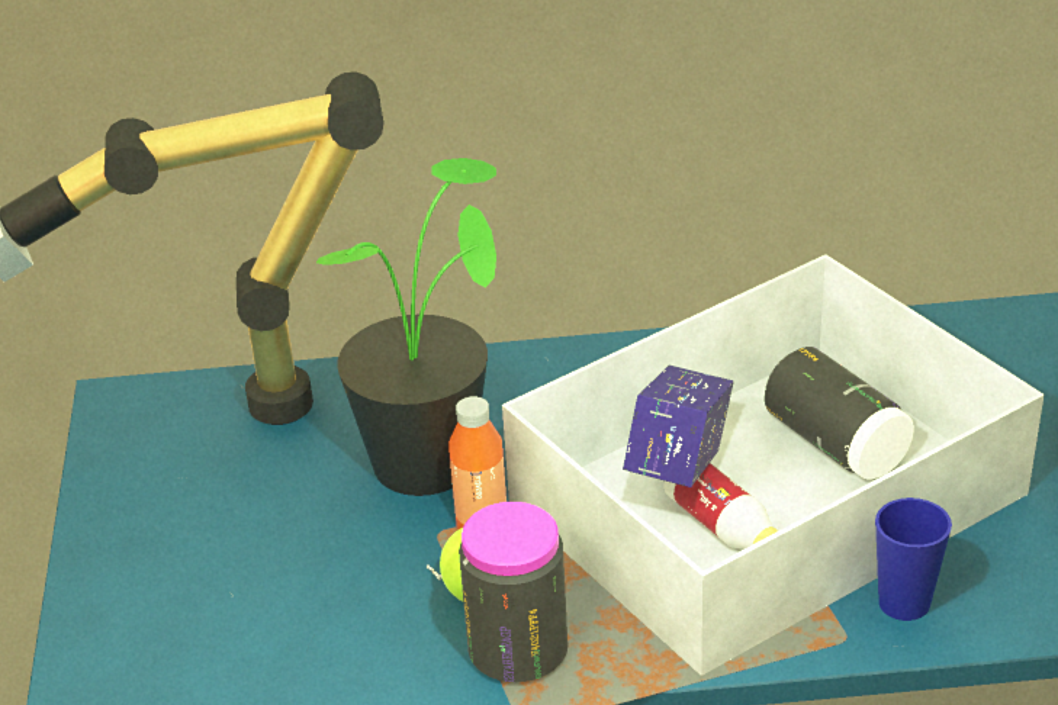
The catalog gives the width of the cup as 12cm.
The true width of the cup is 12cm.
